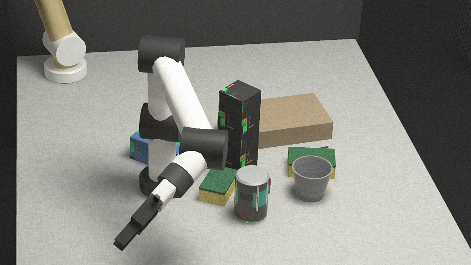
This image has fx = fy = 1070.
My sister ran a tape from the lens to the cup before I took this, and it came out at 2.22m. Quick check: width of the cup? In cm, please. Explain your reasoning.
Distance = 222.0 cm (as stated)
Edges: (293, 172), (327, 184)
Span in pixels = √((327 − 293)² + (184 − 172)²) = 36 px
True span = distance × span in pixels ÷ focal length = 222.0 × 36 ÷ 1070 = 7.5 cm
